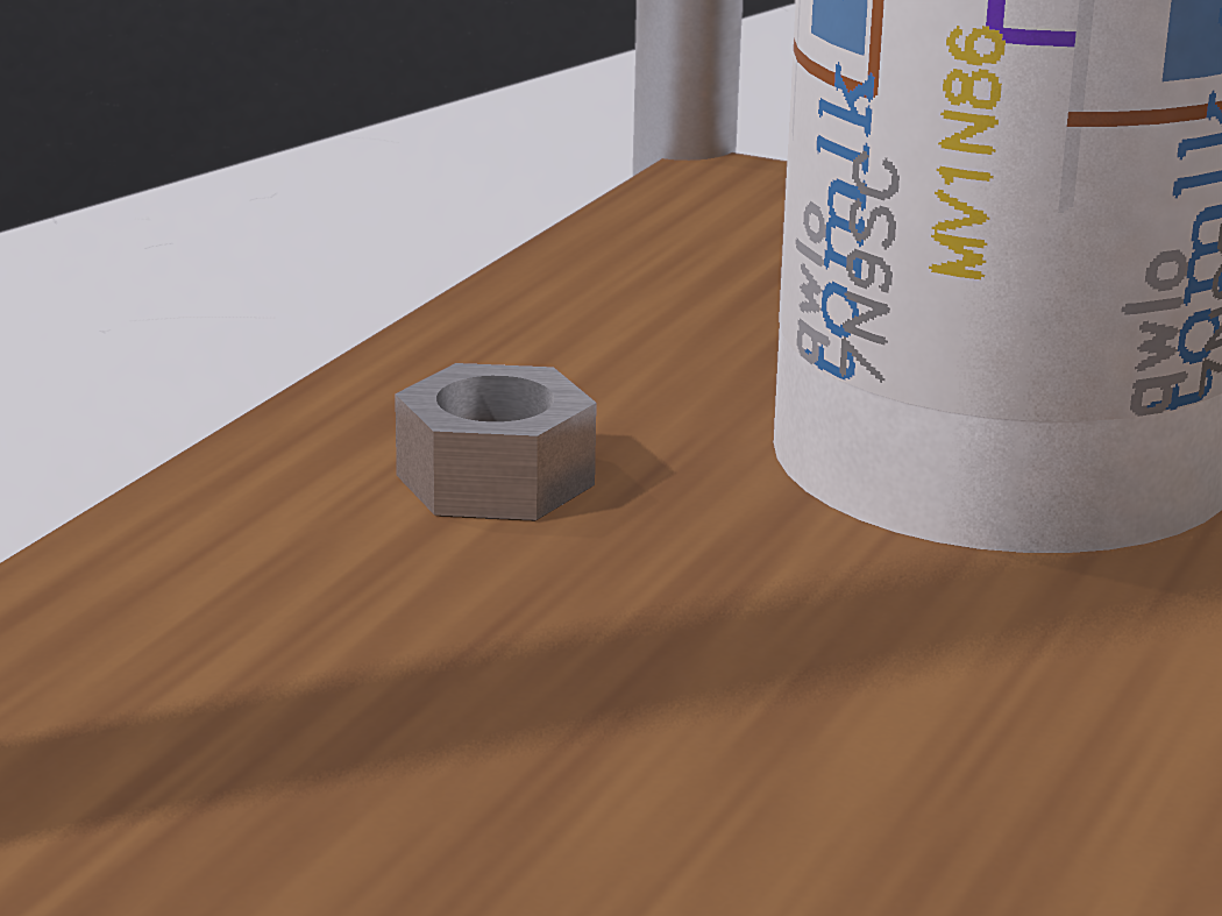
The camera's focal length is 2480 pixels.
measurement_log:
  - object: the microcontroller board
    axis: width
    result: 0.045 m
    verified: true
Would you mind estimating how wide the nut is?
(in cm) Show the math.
Depth ≈ 27.2 cm
Edge pixels: (396, 438), (595, 446)
Size in pixels = √((595 − 396)² + (446 − 438)²) = 199 px
Real size = depth × size in pixels ÷ focal length = 27.2 × 199 ÷ 2480 = 2.2 cm
